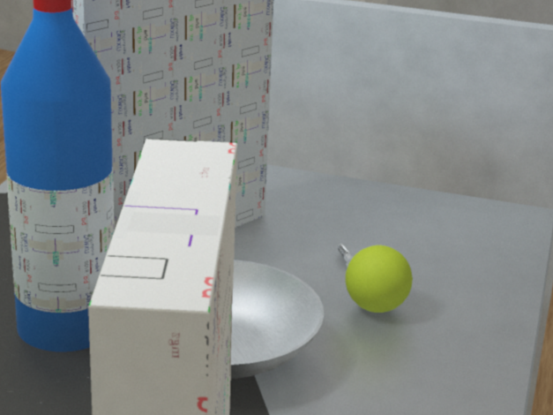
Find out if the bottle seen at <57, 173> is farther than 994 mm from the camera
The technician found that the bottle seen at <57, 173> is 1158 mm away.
yes
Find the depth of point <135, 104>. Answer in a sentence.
It's 1329 mm away.
